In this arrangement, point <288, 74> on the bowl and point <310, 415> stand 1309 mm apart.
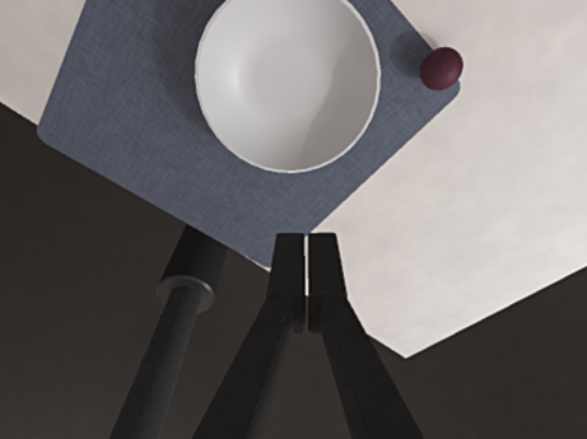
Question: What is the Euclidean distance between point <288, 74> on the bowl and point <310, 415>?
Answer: 1309 mm

